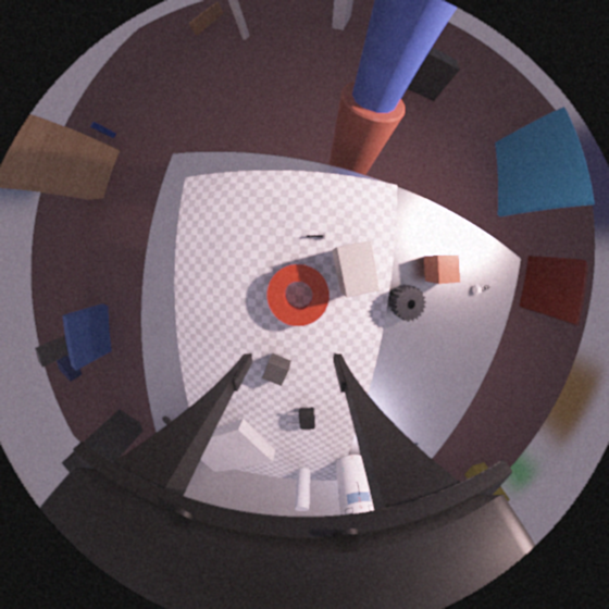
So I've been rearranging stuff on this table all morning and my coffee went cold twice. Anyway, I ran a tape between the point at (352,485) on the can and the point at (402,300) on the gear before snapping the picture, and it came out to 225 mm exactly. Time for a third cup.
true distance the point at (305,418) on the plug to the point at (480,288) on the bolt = 244 mm
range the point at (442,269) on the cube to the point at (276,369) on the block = 179 mm
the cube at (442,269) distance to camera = 157 mm
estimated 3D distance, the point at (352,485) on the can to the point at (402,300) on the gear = 225 mm
